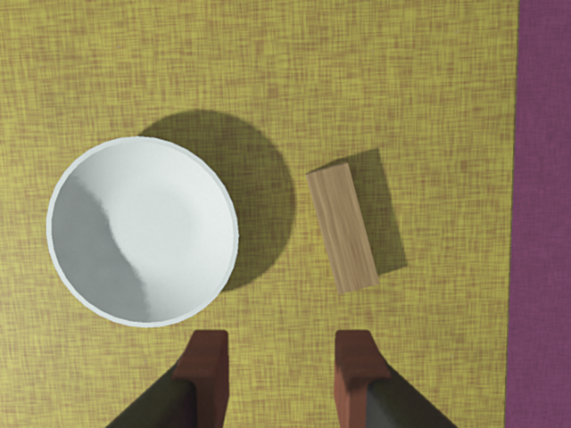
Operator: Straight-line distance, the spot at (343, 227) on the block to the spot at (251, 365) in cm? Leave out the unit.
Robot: 11.7
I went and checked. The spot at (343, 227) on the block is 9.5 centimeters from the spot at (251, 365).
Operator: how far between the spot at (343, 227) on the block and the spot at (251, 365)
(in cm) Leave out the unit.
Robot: 9.5
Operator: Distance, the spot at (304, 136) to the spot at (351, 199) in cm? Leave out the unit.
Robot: 4.1
